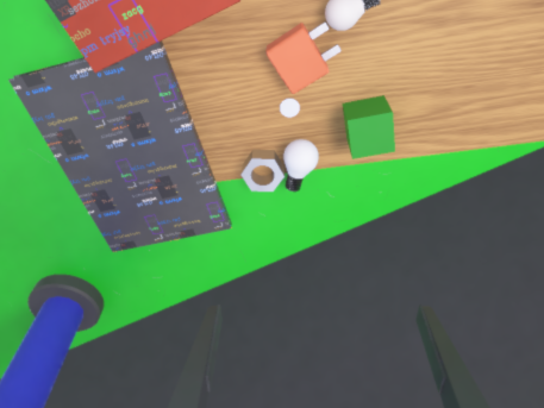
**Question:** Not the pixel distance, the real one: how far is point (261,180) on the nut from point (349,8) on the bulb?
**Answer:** 18.9 centimeters

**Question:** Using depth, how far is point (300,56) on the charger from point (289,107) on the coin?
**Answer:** 6 centimeters

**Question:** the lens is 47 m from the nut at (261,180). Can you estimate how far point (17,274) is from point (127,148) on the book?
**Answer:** 25.6 centimeters

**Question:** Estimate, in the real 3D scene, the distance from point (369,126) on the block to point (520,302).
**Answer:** 45 centimeters

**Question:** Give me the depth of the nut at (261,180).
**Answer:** It looks closer to 47.4 centimeters, so I'd double-check that 47 m.

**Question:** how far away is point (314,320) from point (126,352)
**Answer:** 52.5 centimeters

